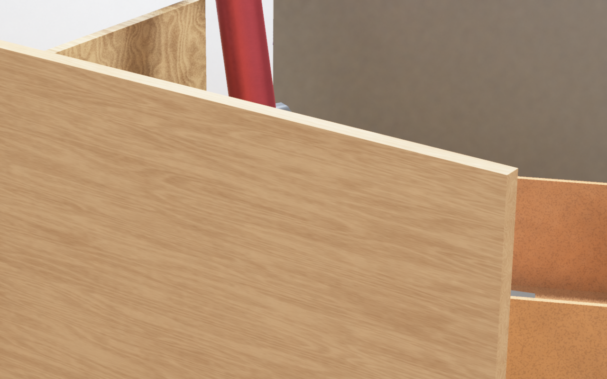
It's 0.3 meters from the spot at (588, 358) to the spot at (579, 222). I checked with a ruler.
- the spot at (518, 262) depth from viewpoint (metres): 1.9
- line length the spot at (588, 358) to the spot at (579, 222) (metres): 0.3
